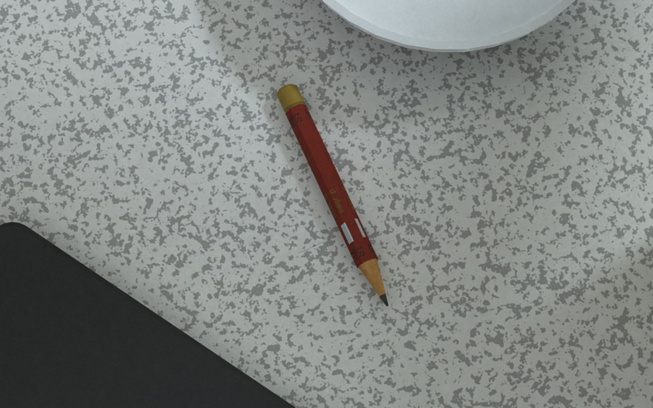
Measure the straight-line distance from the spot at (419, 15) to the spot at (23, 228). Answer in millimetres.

It comes to 156 millimeters.

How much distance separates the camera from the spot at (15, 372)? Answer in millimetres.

497 millimeters from the camera.

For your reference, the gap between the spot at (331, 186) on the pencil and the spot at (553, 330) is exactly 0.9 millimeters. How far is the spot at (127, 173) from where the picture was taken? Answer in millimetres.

Looks like 530 millimeters.

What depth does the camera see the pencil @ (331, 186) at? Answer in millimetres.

That's 520 millimeters.

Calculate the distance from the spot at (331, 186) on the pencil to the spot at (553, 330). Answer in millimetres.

0.9 millimeters can't be right. It looks like about 89 millimeters.

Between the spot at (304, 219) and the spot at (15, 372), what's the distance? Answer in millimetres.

110 millimeters or so.

